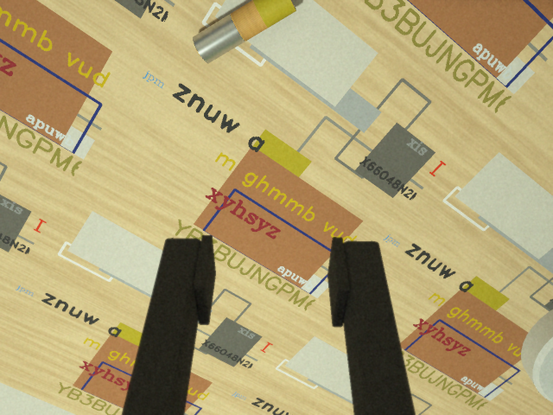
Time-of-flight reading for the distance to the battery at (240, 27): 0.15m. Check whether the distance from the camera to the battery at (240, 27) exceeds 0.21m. no
